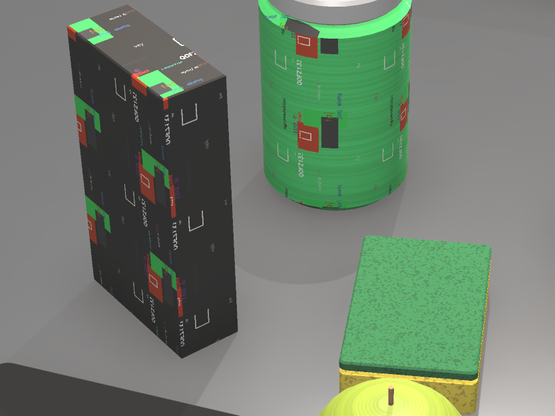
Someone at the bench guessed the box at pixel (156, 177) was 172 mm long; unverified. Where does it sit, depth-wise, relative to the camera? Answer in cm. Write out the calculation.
Physical size ≈ 18.1 cm
Edge pixels: (142, 15), (179, 356)
Apparent size = √((179 − 142)² + (356 − 15)²) = 343 px
Focal length ≈ 1850 px
Depth = focal length × physical size ÷ apparent size = 1850 × 18.1 ÷ 343 = 97.6 cm
